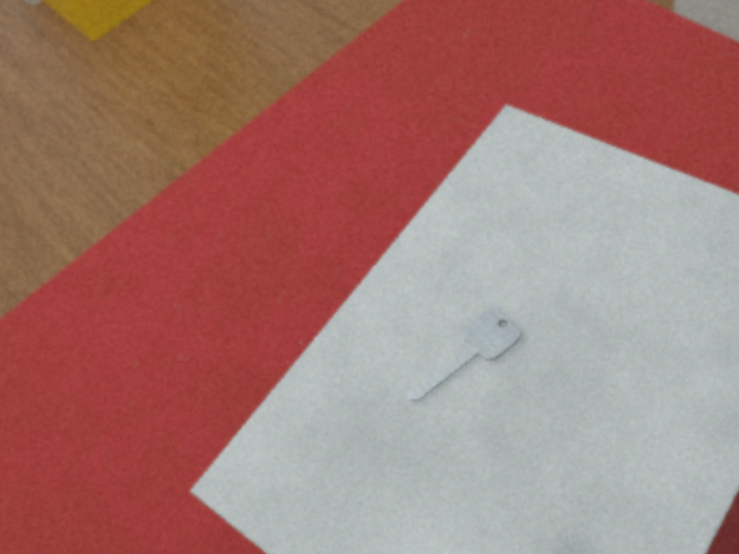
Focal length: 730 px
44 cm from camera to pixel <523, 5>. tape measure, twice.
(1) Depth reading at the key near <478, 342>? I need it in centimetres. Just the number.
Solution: 27.2
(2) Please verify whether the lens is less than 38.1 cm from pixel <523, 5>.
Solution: No.
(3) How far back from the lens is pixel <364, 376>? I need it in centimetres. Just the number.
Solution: 28.2
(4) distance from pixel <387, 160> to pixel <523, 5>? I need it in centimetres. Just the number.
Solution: 13.6
